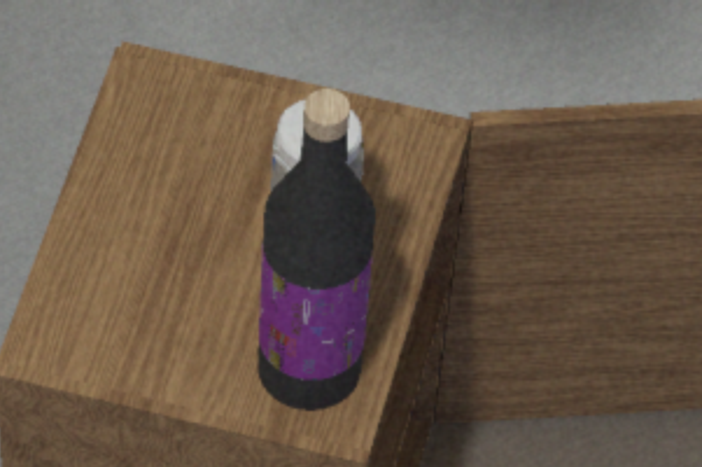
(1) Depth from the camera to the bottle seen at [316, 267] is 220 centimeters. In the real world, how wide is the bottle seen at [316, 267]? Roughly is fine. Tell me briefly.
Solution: 7 centimeters wide.
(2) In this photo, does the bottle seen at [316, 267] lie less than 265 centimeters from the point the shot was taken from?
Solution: Yes
